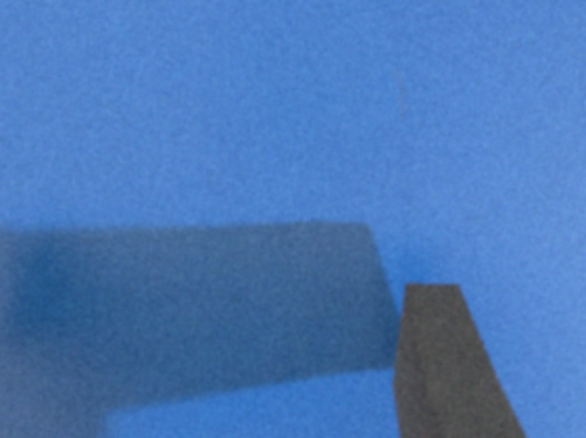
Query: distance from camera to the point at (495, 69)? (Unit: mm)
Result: 134 mm.
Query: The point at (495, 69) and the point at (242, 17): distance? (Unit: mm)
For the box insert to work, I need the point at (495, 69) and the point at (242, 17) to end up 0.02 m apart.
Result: 39 mm.
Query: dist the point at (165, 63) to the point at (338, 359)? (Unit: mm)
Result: 53 mm.
